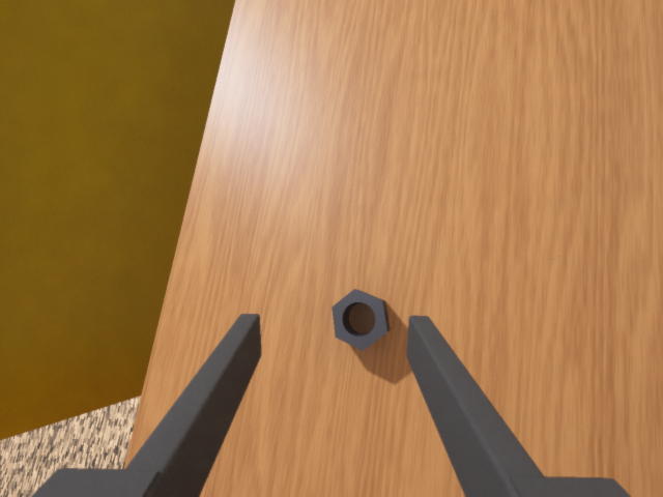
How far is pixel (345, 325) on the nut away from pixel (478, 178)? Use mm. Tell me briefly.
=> Measured point to point, pixel (345, 325) on the nut and pixel (478, 178) are 127 millimeters apart.
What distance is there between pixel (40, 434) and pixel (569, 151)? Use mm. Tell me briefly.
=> As the crow flies, pixel (40, 434) to pixel (569, 151) is 2162 millimeters.
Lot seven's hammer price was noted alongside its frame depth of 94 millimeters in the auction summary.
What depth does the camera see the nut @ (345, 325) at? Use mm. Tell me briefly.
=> The distance between the lens and the nut @ (345, 325) is 177 millimeters.
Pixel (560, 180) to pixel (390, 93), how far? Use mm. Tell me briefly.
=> The Euclidean distance from pixel (560, 180) to pixel (390, 93) measures 129 millimeters.
